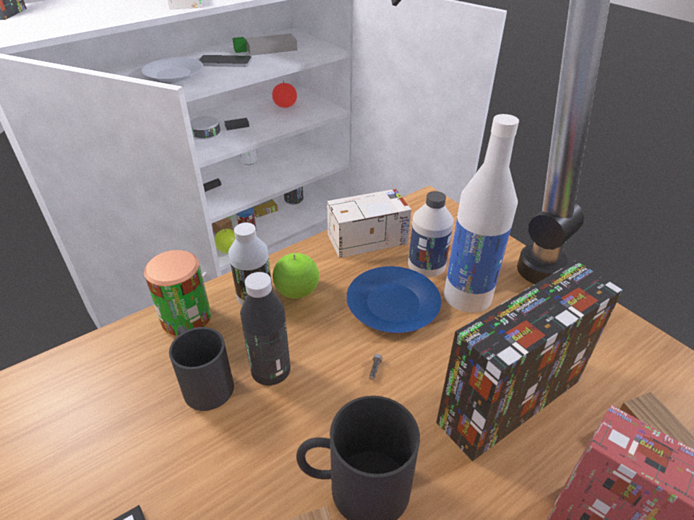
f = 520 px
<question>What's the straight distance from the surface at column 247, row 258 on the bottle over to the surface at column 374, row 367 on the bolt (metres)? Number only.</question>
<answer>0.238</answer>
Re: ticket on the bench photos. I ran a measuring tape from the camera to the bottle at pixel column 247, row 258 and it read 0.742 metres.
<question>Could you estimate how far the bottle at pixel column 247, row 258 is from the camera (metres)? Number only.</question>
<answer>0.742</answer>
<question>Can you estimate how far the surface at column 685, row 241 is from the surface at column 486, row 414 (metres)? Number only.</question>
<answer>1.918</answer>
